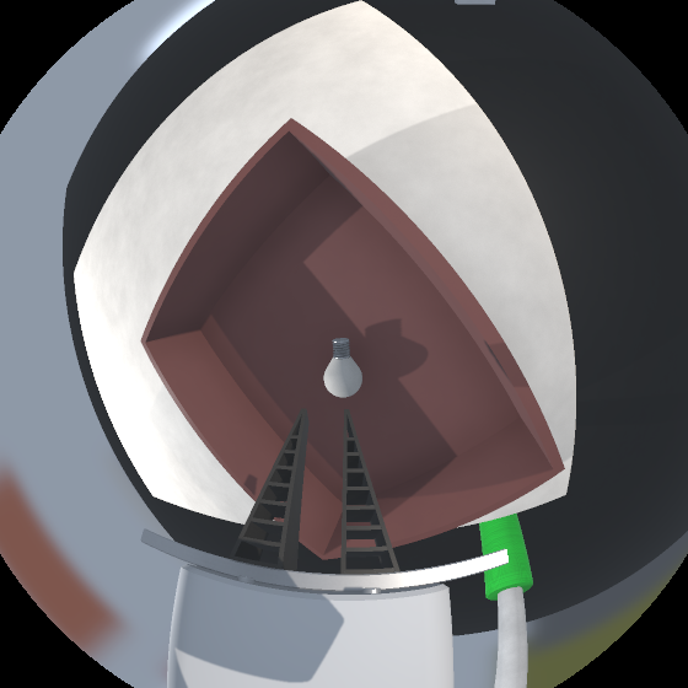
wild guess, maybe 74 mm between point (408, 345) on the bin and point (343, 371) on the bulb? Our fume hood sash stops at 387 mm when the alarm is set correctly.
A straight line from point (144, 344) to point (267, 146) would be 206 mm long.
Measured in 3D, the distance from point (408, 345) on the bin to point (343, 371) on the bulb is 57 mm.
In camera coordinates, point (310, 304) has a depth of 215 mm.
